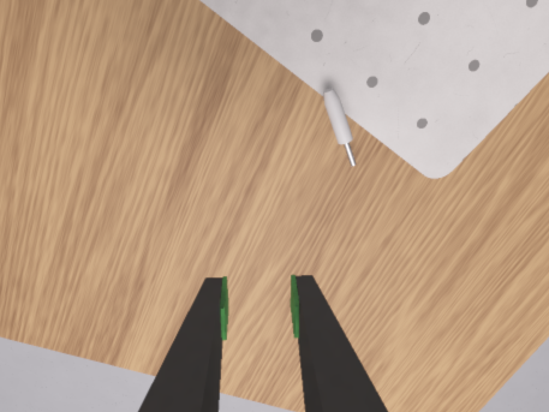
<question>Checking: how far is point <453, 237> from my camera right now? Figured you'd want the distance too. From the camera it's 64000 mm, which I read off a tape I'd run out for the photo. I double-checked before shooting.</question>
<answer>64000 mm can't be right. It looks like about 310 mm.</answer>
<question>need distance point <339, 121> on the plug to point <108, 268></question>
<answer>Approximately 192 mm.</answer>
